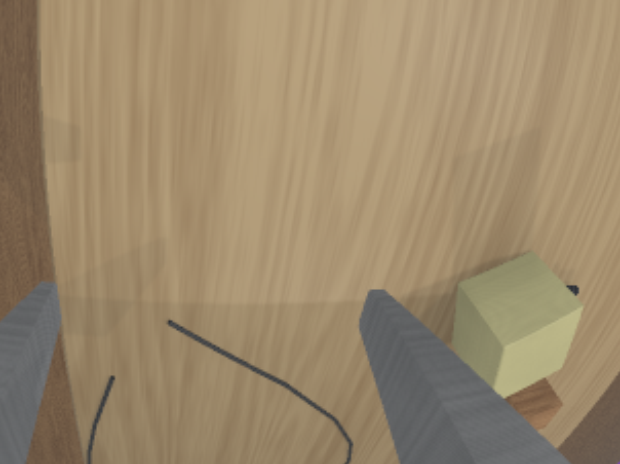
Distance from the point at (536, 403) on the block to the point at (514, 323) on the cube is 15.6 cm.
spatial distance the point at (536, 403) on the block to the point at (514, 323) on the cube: 15.6 cm.
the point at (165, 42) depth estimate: 16.2 cm.
